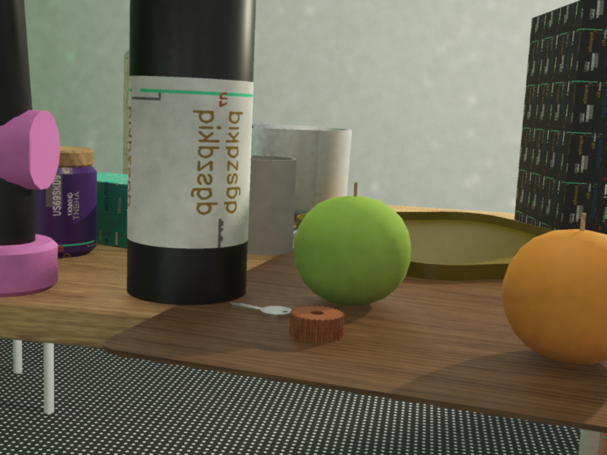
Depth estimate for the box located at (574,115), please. The camera is separated from the box located at (574,115) by 34.5 inches.
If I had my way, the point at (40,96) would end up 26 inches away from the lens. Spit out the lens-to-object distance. Seen from the camera, the point at (40,96) lies at a depth of 180.6 inches.
